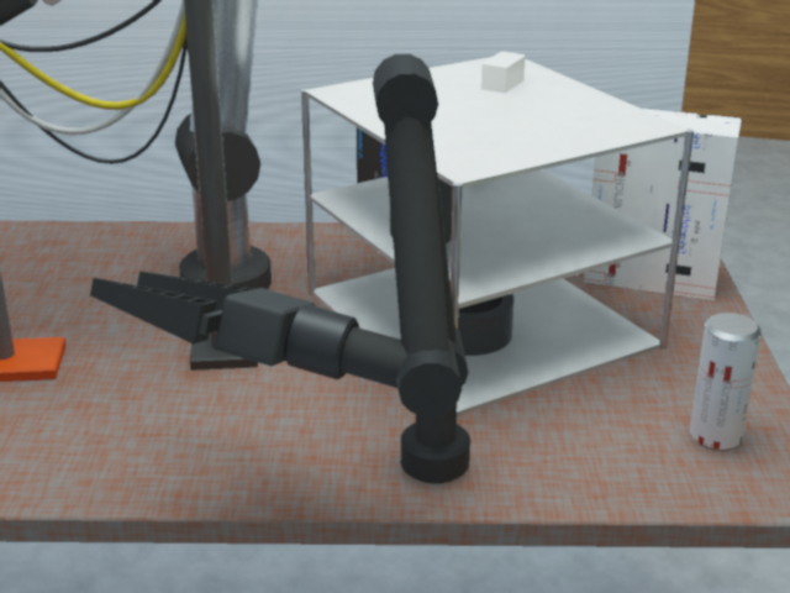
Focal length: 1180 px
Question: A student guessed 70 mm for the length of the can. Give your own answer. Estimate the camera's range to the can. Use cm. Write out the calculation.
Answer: True size ≈ 13.9 cm
Opposite edges: (713, 448), (735, 314)
Size in the image = √((735 − 713)² + (448 − 314)²) = 136 px
Distance from the camera = focal length × true size / size in the image = 1180 × 13.9 / 136 = 120.6 cm
